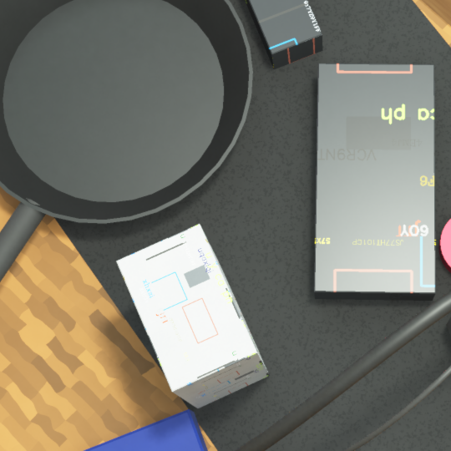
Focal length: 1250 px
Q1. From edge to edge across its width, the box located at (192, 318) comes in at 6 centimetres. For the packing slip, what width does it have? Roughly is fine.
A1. 6 centimetres.

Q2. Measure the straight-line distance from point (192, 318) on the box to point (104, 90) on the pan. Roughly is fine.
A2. 27 centimetres.

